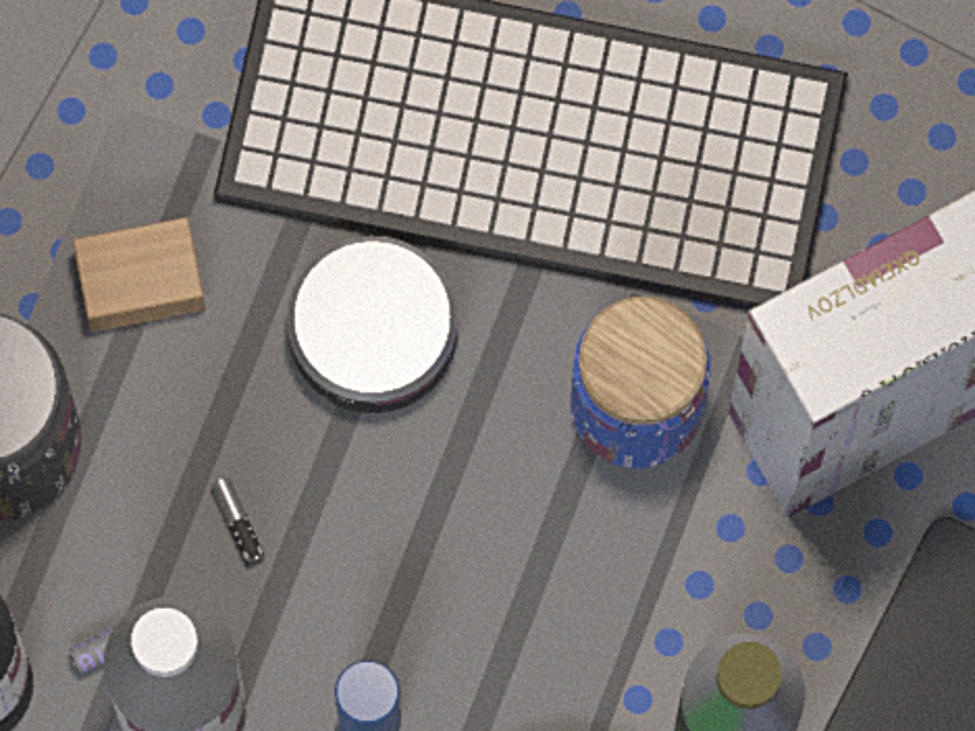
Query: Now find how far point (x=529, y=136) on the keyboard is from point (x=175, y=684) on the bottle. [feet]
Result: The vector from point (x=175, y=684) on the bottle to point (x=529, y=136) on the keyboard has a length of 1.2 feet.
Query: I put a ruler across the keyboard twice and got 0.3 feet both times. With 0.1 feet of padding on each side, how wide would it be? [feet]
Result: That would be 0.5 feet.
